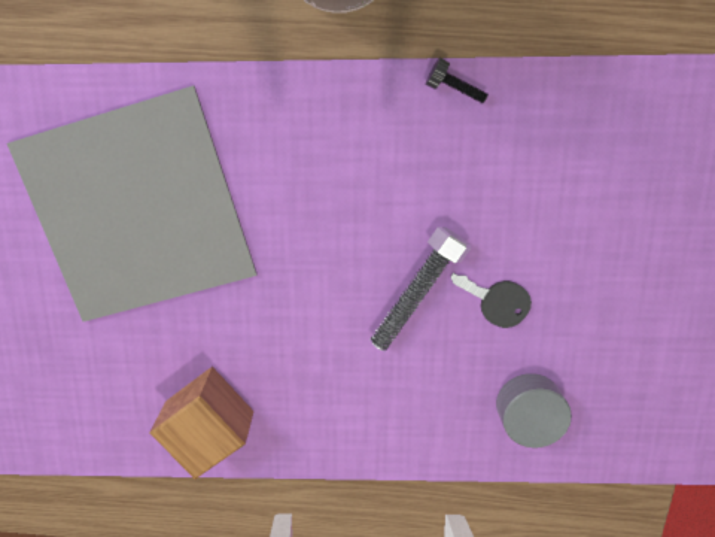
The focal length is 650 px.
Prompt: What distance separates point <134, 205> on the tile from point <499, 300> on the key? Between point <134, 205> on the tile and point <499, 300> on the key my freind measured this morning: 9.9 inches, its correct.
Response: 9.9 inches

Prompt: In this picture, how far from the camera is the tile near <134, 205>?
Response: 16.4 inches

